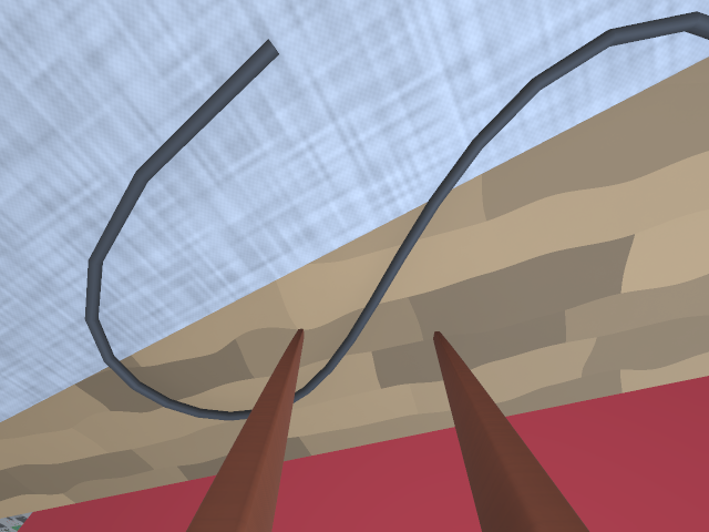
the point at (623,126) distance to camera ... 10.6 cm
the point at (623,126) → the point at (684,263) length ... 7.6 cm
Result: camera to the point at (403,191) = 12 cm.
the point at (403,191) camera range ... 12 cm
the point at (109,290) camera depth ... 14 cm
